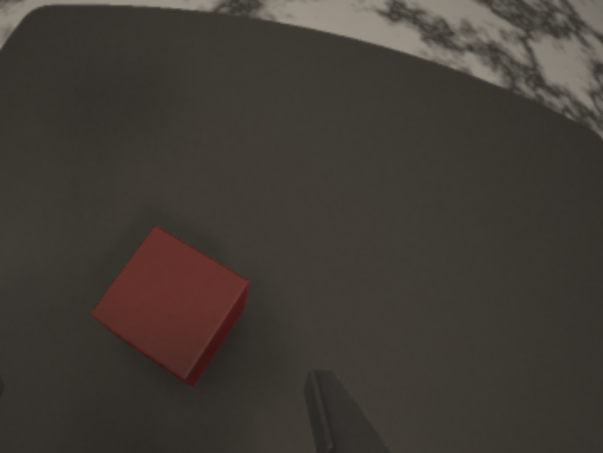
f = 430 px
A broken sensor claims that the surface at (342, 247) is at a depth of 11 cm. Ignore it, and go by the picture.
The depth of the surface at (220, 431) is 17.2 cm.
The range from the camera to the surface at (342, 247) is 22 cm.
